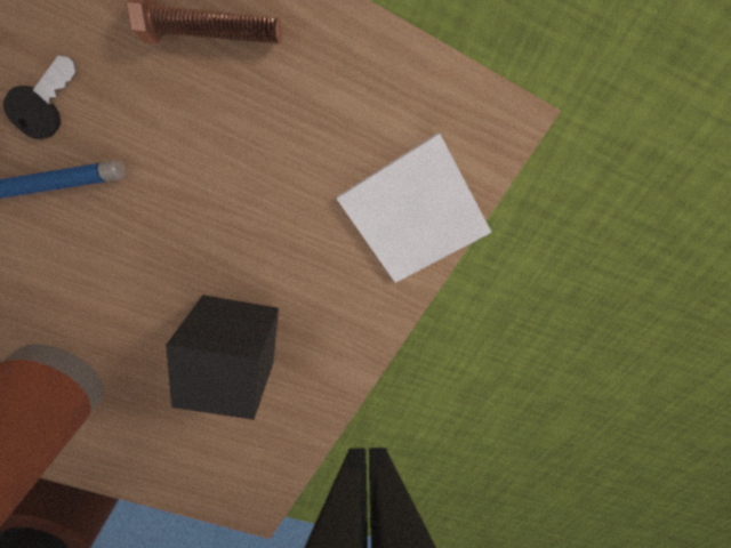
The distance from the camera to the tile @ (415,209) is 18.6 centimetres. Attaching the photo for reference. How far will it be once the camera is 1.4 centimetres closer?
17.2 centimetres.
